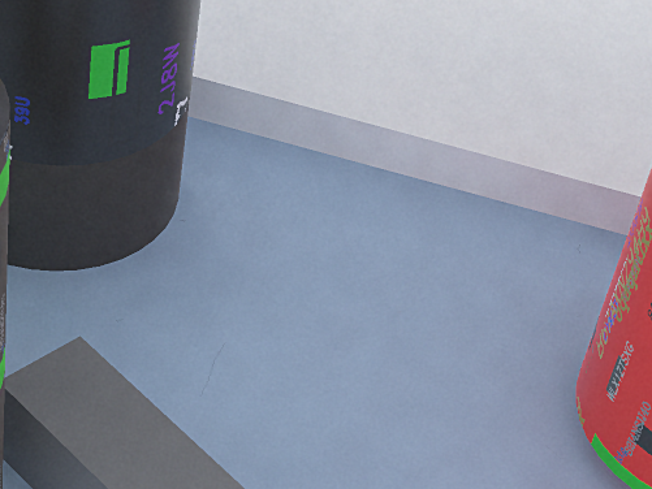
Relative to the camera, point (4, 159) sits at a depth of 36.2cm.
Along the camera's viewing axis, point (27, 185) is 49.3cm out.
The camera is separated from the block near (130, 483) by 42.9cm.
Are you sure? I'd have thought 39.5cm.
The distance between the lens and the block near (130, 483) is 42.9cm.
